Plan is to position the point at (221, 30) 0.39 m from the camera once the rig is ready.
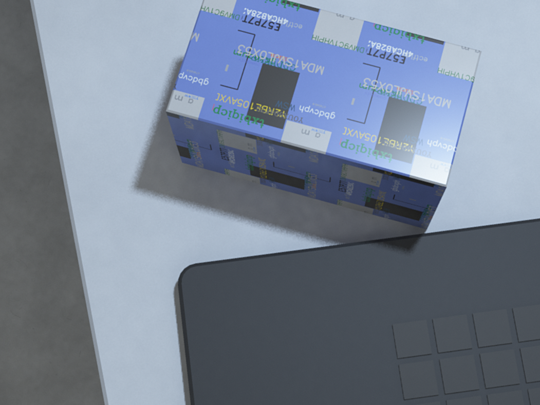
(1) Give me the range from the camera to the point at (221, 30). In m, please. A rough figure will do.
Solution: 0.5 m
